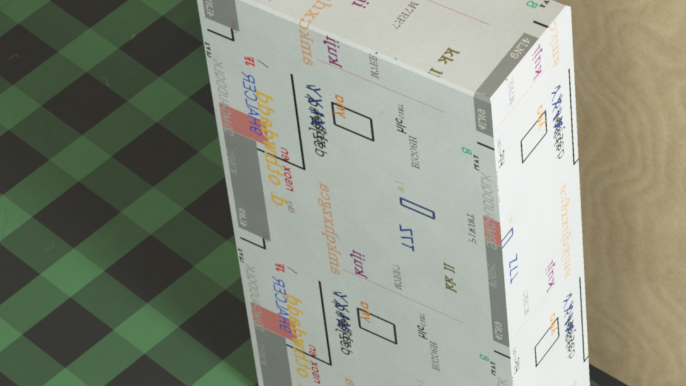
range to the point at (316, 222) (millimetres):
917
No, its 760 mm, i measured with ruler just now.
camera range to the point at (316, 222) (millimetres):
760
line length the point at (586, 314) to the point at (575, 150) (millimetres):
80
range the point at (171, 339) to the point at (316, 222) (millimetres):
92
